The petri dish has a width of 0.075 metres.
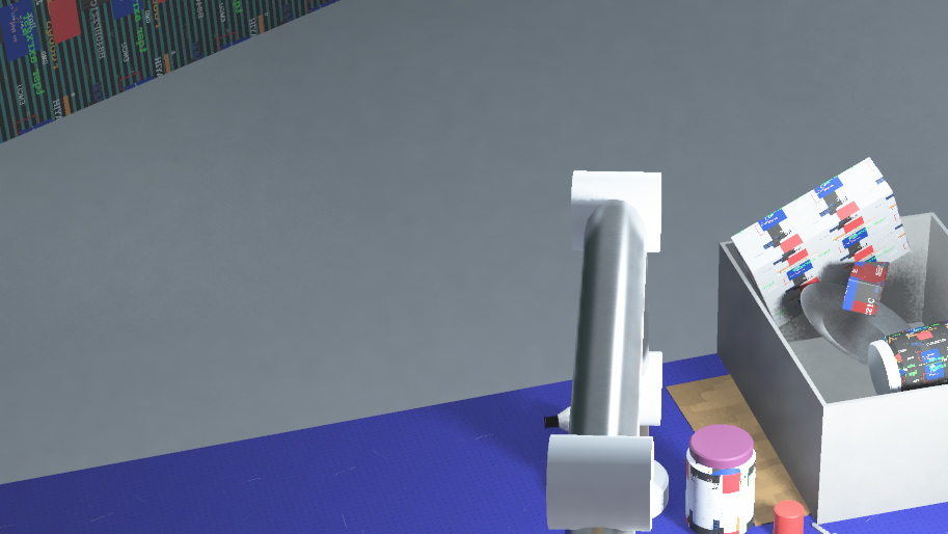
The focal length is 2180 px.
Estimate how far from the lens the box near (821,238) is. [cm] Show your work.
True size ≈ 20.4 cm
Opposite edges: (751, 283), (894, 201)
Size in the image = √((894 - 751)² + (283 - 201)²) = 165 px
Distance from the camera = focal length · true size / size in the image = 2180 · 20.4 / 165 = 269.5 cm
